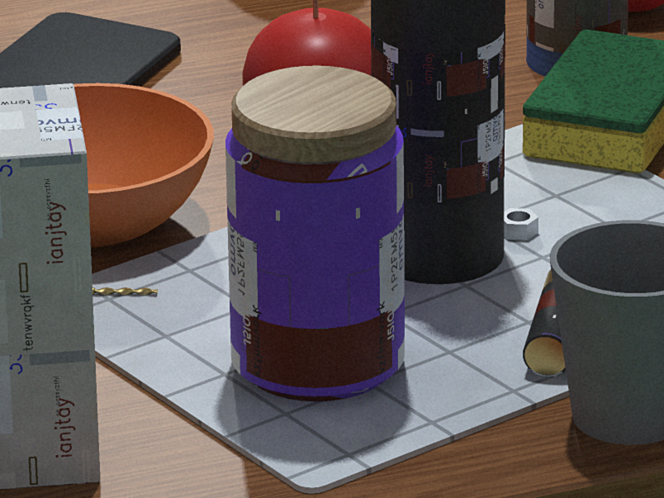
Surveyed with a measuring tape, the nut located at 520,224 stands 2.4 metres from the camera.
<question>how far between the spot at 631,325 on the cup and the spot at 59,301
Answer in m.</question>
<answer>0.27</answer>
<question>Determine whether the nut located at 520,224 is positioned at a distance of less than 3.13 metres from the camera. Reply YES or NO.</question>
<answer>YES.</answer>
